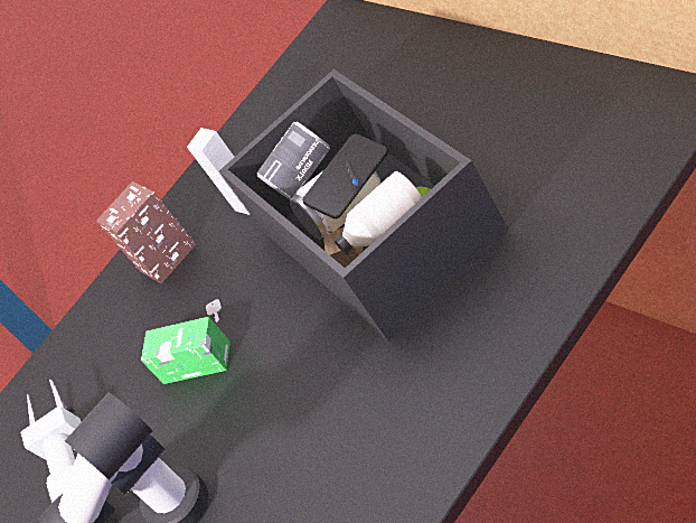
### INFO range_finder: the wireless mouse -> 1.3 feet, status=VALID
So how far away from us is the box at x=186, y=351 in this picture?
7.1 feet

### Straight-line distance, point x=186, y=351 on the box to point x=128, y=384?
0.6 feet

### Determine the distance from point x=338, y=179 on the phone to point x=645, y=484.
3.4 feet

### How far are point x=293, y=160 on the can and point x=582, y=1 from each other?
1.8 feet

